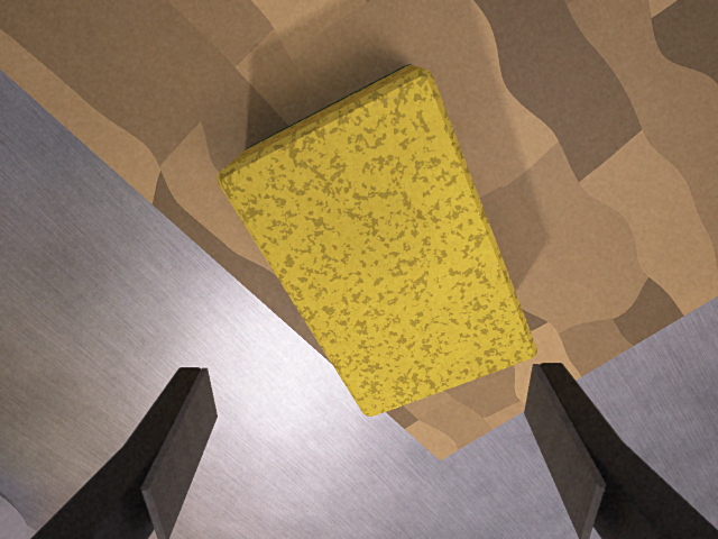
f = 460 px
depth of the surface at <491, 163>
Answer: Estimated at 17.8 cm.
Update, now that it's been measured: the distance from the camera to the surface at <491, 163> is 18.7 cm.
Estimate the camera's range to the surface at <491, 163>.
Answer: No need to estimate: it's 18.7 cm.
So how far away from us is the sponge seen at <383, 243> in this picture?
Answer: The camera is 15.8 cm from the sponge seen at <383, 243>.
